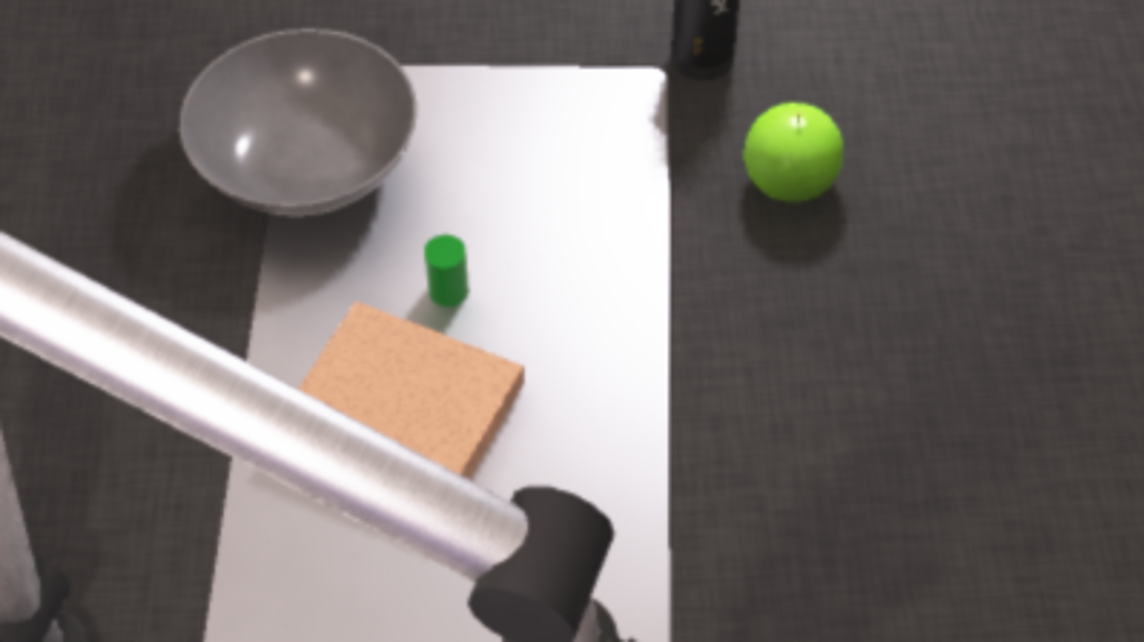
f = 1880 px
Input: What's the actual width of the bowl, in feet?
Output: 0.6 feet
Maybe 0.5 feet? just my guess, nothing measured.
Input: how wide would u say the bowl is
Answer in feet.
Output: 0.6 feet
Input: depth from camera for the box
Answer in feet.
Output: 4.5 feet
